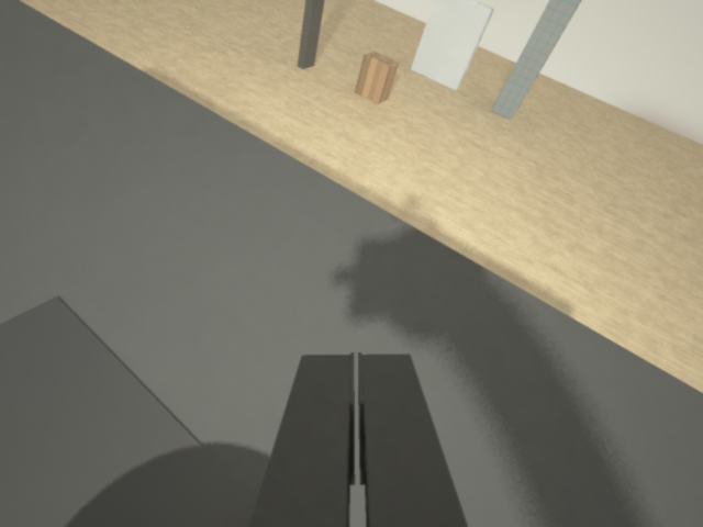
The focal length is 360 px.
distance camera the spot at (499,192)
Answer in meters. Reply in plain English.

The camera sees the spot at (499,192) at a depth of 1.804 meters.

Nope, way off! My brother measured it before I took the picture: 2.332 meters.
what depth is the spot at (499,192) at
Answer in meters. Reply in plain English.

Along the camera's viewing axis, the spot at (499,192) is 2.332 meters out.

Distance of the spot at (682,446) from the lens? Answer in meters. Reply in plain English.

The distance between the lens and the spot at (682,446) is 0.393 meters.

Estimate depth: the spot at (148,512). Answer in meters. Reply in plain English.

The distance between the lens and the spot at (148,512) is 0.249 meters.

